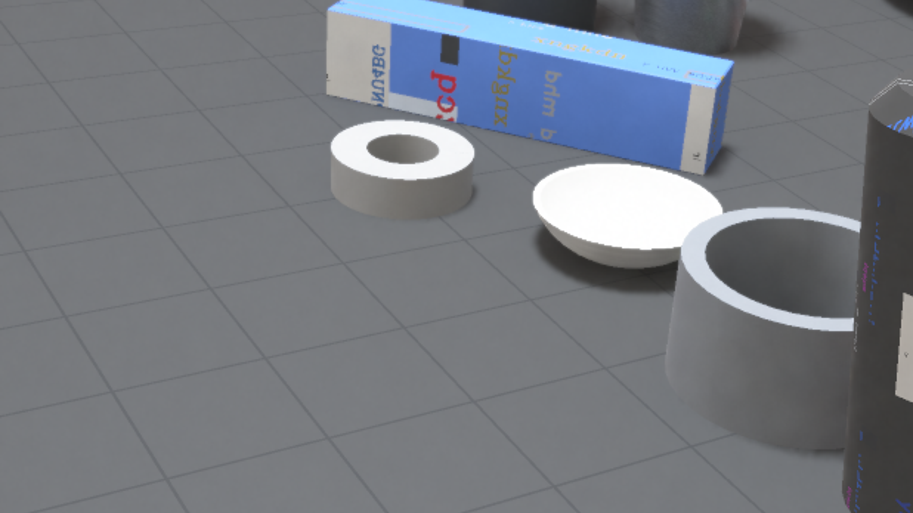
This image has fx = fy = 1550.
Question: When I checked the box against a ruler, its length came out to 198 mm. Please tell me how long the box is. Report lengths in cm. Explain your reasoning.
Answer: True size = 19.8 cm (as stated)
There's nothing to calculate: the length is 19.8 cm.
